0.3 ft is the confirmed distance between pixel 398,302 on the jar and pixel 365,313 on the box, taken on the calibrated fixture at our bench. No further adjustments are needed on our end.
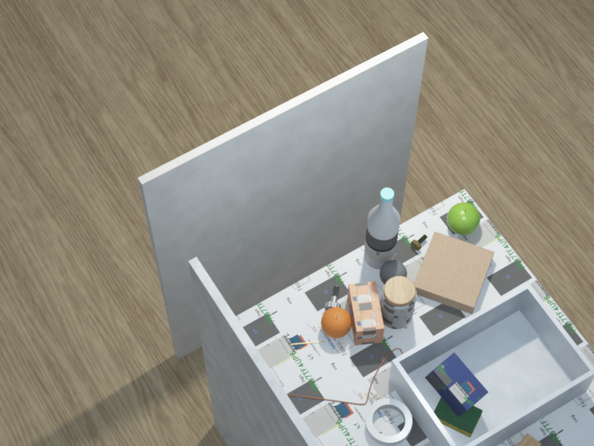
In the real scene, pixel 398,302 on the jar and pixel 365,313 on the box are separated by 0.3 ft, point to point.
